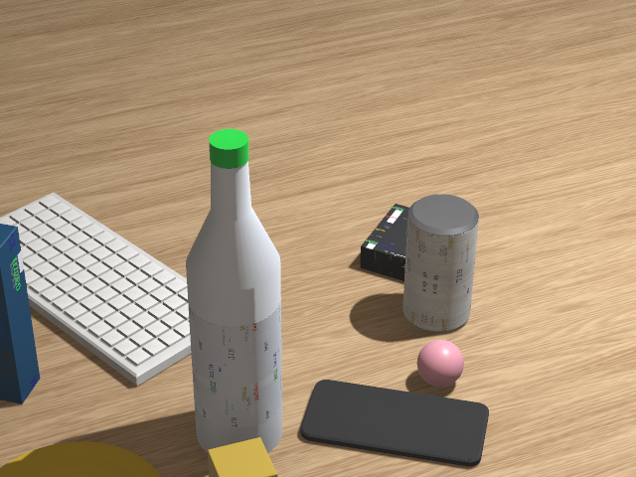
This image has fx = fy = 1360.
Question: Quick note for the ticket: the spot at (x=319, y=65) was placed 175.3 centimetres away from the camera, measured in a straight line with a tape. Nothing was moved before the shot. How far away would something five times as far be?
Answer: 876.5 centimetres

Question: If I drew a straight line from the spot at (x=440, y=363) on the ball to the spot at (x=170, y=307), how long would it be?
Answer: approx. 27.4 centimetres

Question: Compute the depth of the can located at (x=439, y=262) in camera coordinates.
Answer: approx. 126.1 centimetres

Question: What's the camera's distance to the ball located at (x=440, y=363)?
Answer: approx. 122.4 centimetres

